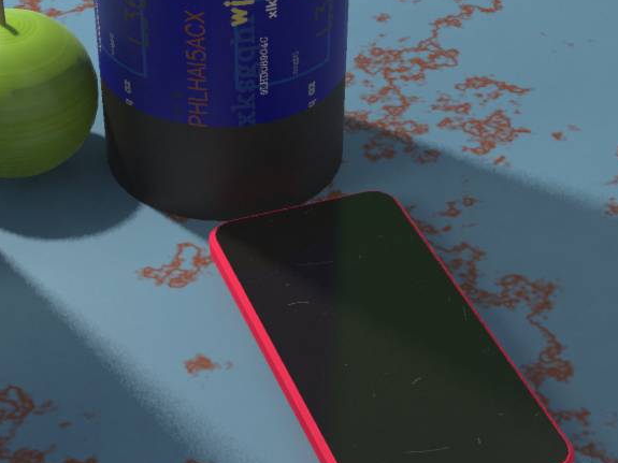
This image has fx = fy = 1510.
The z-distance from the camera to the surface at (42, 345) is 478 millimetres.
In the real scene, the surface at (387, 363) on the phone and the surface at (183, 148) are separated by 109 millimetres, point to point.
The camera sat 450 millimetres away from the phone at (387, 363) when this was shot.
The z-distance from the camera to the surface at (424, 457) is 420 millimetres.
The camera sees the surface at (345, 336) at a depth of 459 millimetres.
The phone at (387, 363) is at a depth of 450 millimetres.
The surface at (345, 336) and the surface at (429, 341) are 26 millimetres apart.
